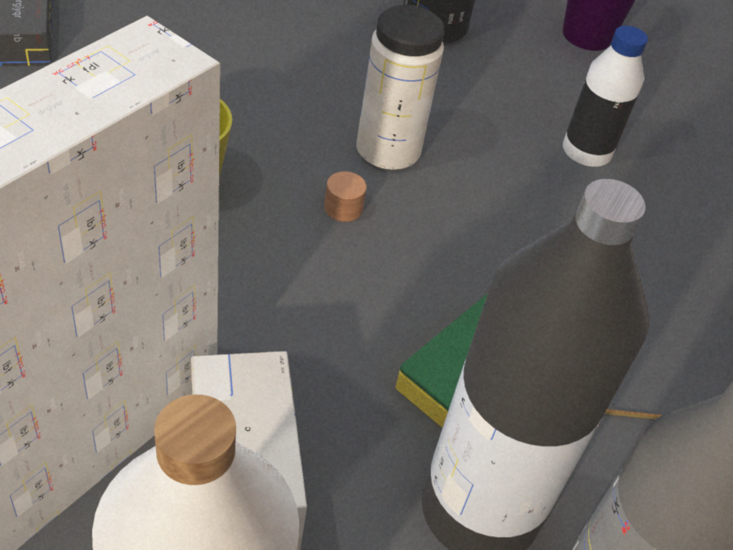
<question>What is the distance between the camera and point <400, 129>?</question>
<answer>0.886m</answer>
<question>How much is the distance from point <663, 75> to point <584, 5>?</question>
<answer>0.121m</answer>
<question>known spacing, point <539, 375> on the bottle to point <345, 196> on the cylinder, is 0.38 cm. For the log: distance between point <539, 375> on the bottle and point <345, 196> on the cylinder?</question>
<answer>Roughly 0.378m. The 0.38 cm figure must have the wrong number or unit.</answer>
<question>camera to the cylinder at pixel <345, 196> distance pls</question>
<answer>0.856m</answer>
